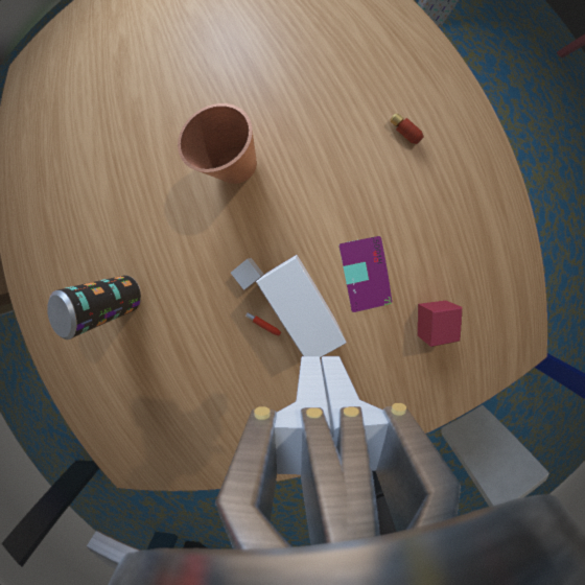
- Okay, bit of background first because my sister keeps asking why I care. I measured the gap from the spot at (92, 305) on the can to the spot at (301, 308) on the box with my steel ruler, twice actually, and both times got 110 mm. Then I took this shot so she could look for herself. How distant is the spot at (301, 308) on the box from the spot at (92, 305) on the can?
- 110 mm
